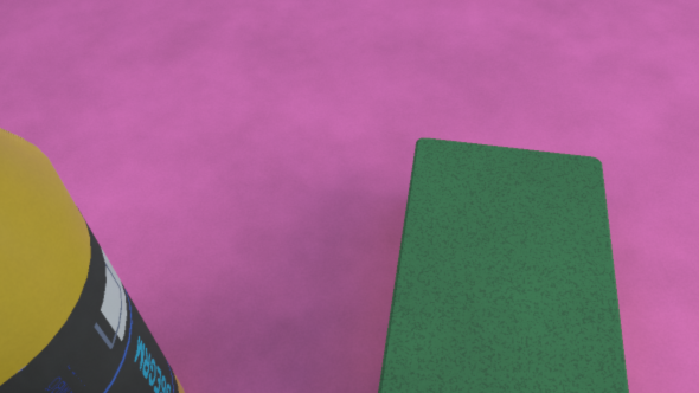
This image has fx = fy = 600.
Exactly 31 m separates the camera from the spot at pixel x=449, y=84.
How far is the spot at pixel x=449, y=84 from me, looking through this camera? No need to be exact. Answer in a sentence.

31 m can't be right. It looks like about 31 cm.

